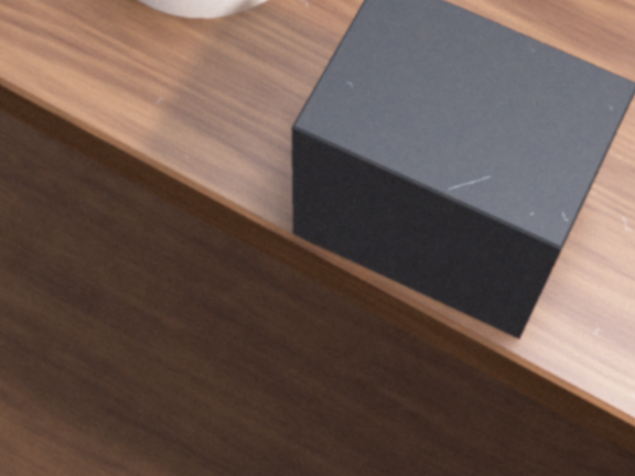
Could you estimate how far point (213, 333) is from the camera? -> 1203 millimetres.
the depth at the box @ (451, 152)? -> 405 millimetres.
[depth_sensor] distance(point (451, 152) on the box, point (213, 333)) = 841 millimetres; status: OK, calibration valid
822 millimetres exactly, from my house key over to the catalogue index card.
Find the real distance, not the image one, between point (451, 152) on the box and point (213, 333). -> 841 millimetres.
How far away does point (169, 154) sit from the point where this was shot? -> 510 millimetres.
